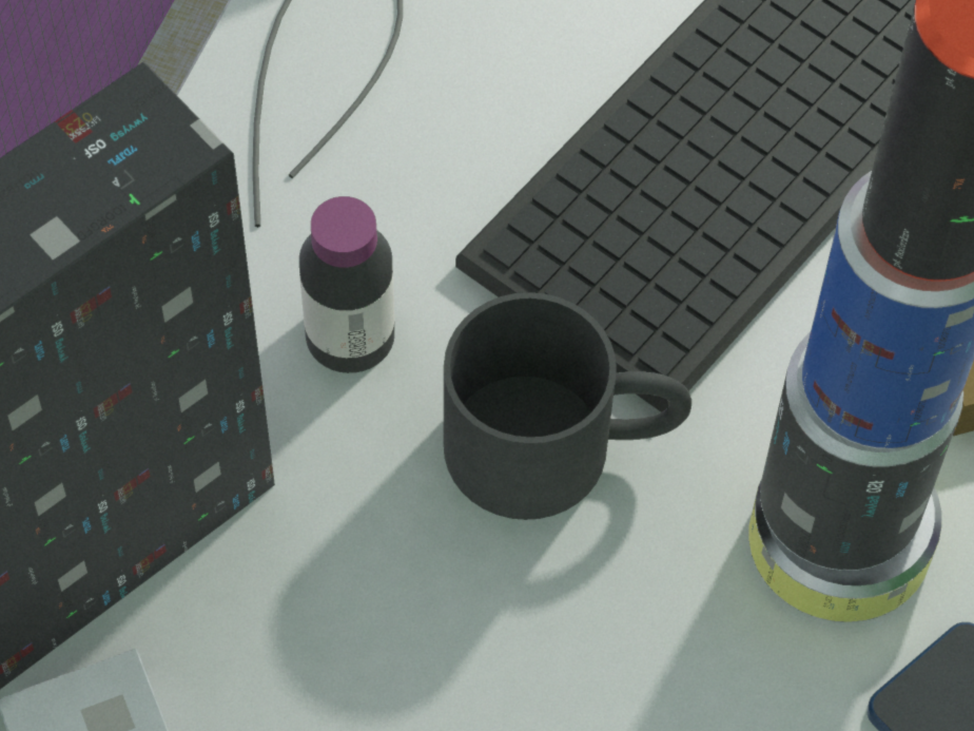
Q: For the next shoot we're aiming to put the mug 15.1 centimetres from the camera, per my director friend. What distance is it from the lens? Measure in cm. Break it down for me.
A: Real span ~ 9.8 cm
Edge pixels: (447, 466), (610, 342)
Apparent span = sqrt((610 - 447)**2 + (466 - 342)**2) = 205 px
Focal length ~ 2660 px
Depth = focal length * real span / apparent span = 2660 * 9.8 / 205 = 127.2 cm
